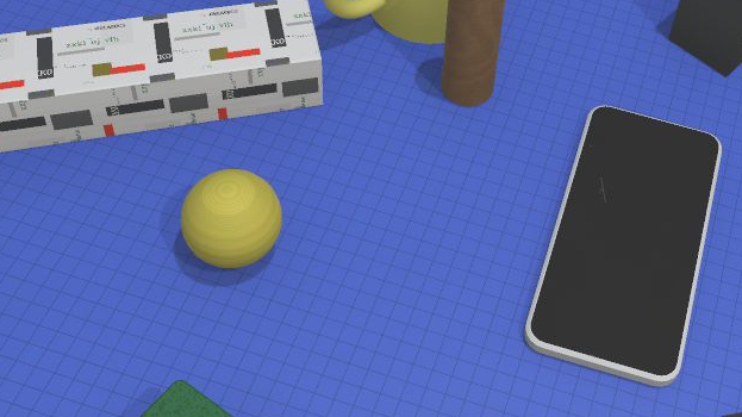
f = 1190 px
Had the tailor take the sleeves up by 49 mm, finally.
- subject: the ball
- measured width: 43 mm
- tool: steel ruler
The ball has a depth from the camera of 509 mm.
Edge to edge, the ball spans 43 mm.
